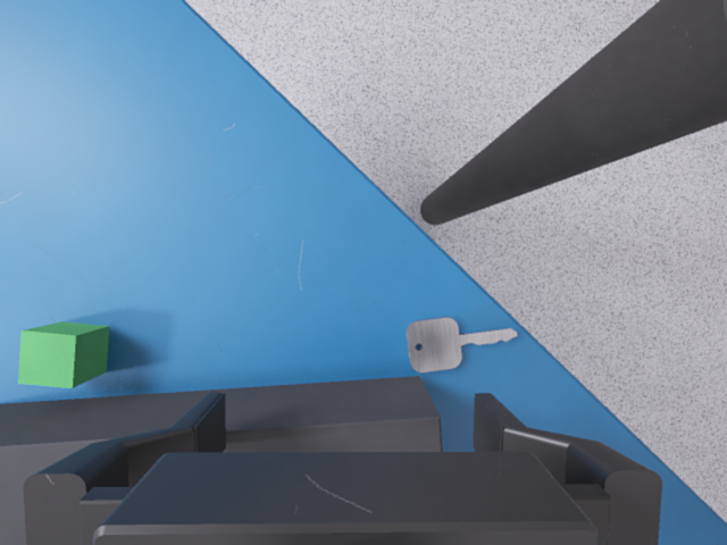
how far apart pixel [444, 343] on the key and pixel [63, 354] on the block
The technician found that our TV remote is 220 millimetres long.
187 millimetres.
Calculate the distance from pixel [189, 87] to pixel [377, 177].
942 millimetres.
